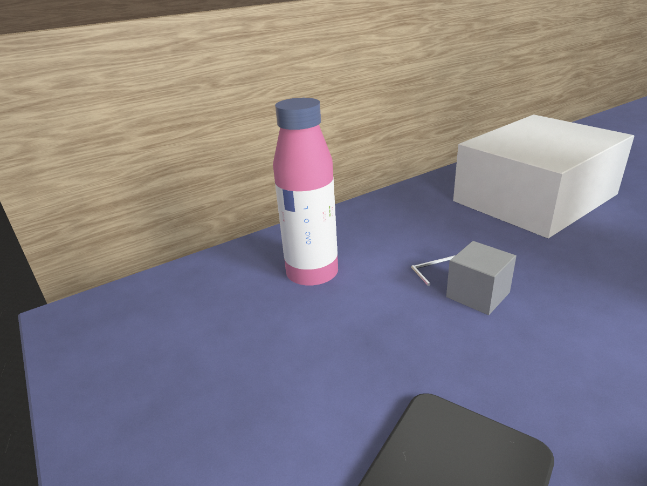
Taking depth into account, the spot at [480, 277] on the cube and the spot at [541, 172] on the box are 129 mm apart.
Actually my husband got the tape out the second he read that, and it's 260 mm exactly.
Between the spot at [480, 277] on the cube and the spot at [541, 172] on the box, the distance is 260 mm.
